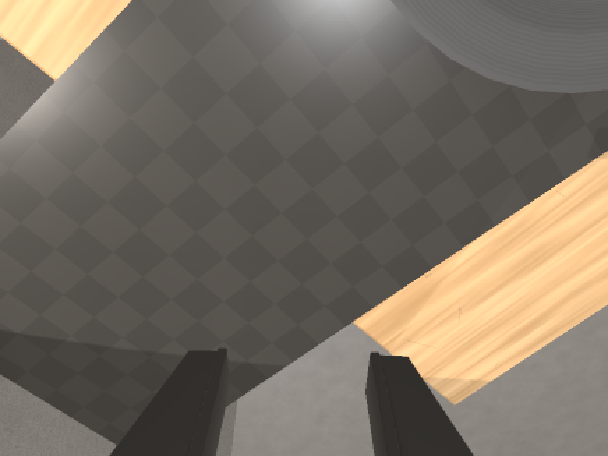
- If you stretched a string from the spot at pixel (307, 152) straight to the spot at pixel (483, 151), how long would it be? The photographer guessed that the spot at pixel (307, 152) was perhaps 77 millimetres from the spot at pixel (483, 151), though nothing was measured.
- 90 millimetres
